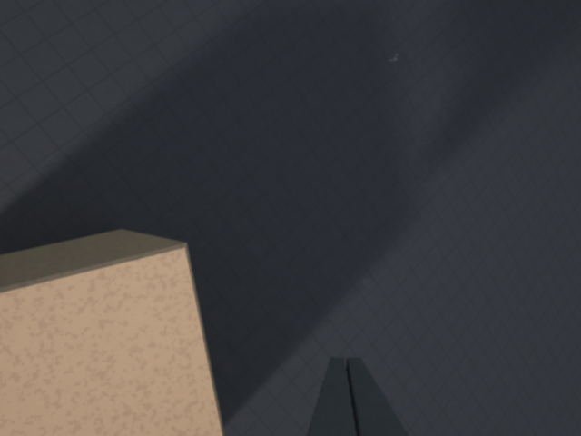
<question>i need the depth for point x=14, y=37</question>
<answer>14.7 cm.</answer>
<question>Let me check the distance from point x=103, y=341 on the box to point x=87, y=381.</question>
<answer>0.8 cm.</answer>
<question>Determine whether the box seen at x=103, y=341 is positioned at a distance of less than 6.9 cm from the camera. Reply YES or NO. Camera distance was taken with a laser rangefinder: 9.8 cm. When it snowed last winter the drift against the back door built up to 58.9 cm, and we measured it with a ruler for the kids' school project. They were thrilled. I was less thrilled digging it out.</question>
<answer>NO.</answer>
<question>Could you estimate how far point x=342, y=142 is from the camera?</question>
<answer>20.4 cm.</answer>
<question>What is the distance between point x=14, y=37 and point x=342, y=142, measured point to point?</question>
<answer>11.6 cm.</answer>
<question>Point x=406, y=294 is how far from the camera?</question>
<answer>22.2 cm.</answer>
